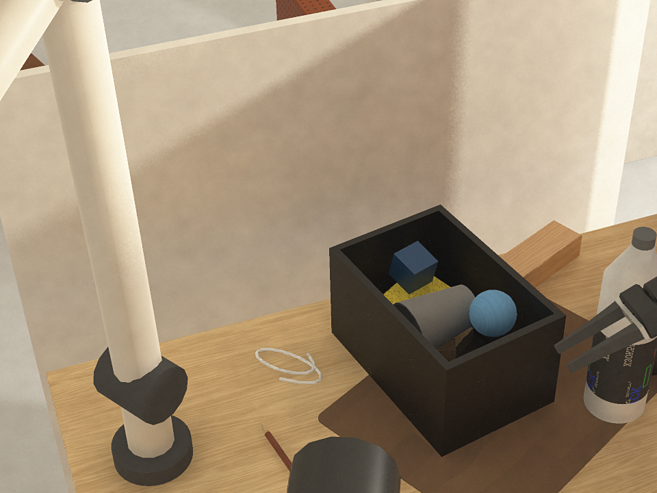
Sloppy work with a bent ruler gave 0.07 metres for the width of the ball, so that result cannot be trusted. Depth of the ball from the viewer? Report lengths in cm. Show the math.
Real size ~ 6.4 cm
Endpoints: (469, 313), (516, 313)
Size in the image = 516 - 469 = 47 px
Focal length ~ 1180 px
Depth = focal length * real size / size in the image = 1180 * 6.4 / 47 = 160.7 cm
